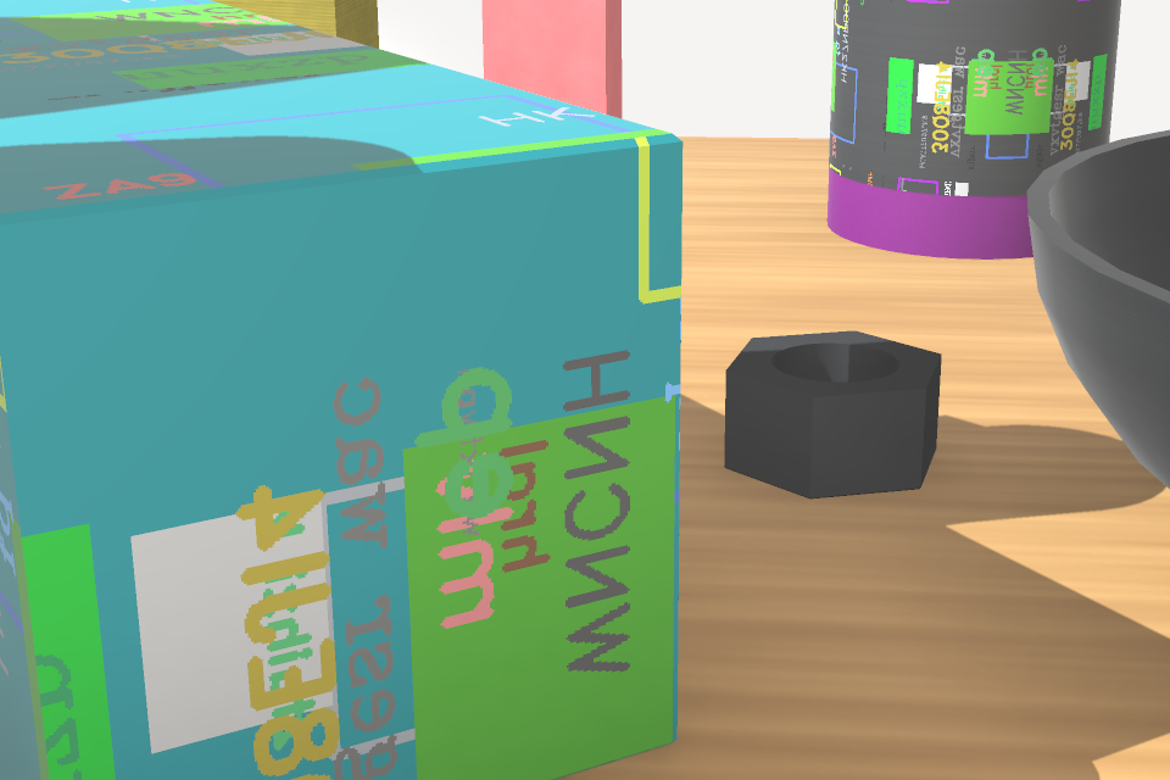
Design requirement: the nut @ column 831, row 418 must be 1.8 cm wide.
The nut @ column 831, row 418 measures 3.4 cm across.
